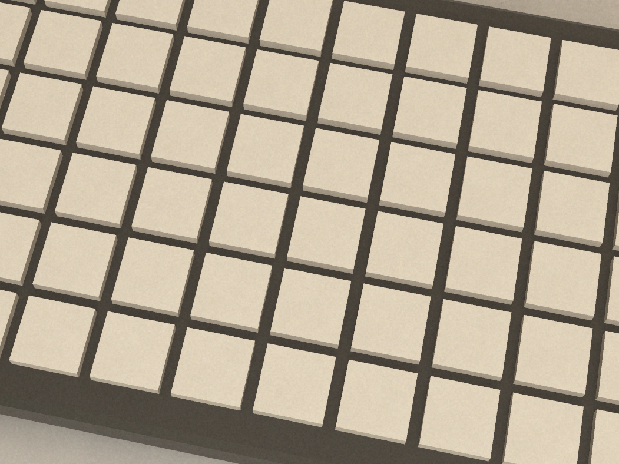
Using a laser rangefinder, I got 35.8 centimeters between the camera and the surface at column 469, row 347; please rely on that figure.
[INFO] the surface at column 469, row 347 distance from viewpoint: 35.8 centimeters.
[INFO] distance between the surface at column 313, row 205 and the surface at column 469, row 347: 6.3 centimeters.
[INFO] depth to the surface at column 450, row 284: 36.5 centimeters.
